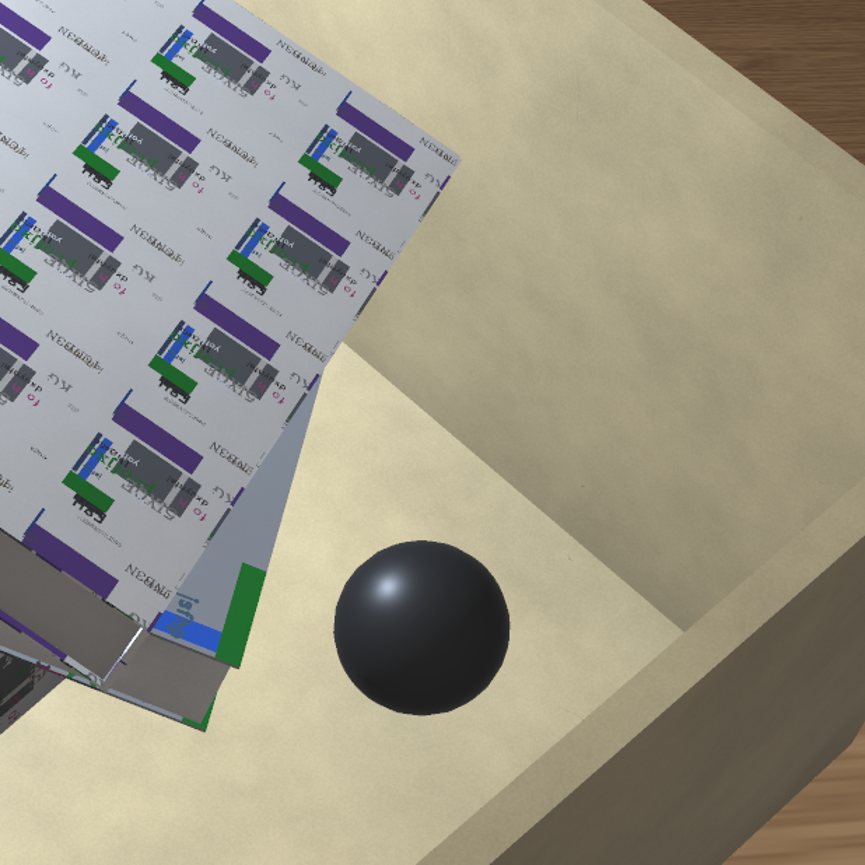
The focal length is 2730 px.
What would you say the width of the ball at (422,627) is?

2.2 in, roughly.

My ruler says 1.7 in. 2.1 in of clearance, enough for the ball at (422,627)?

yes

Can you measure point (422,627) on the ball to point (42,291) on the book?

It comes to 6.3 in.

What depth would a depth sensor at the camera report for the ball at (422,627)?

The camera is 26.3 in from the ball at (422,627).

